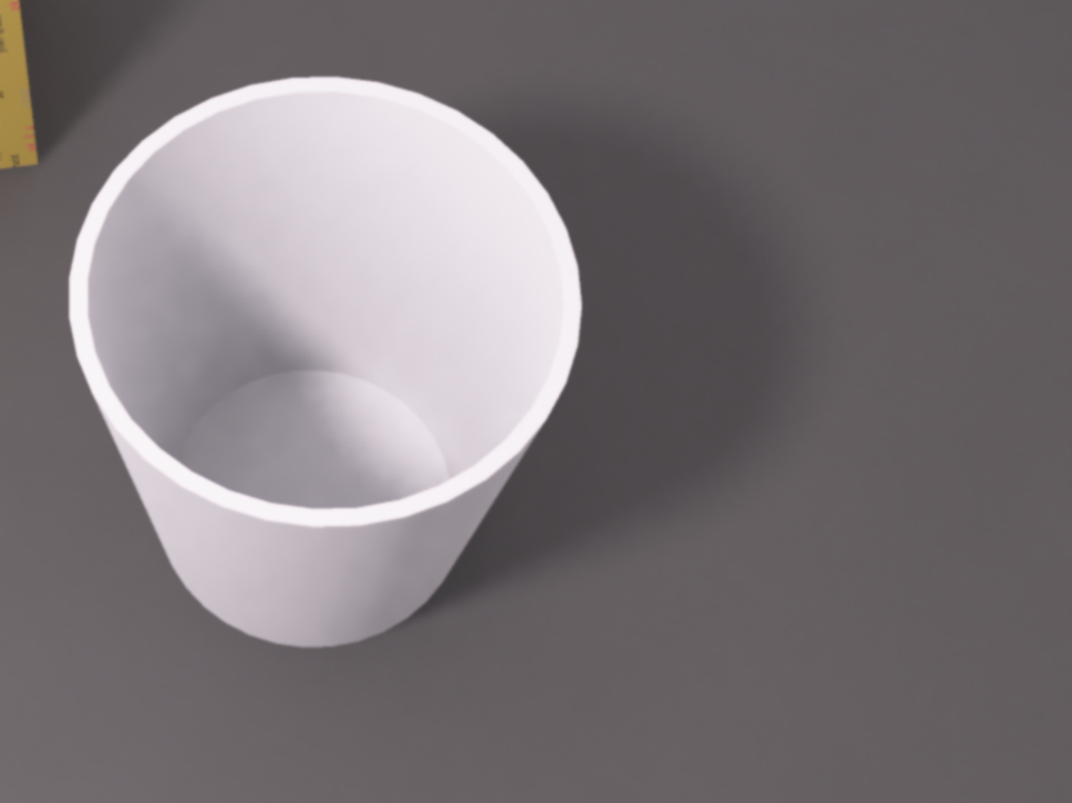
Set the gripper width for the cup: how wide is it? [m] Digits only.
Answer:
0.087
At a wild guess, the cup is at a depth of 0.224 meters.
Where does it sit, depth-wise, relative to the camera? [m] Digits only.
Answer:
0.558
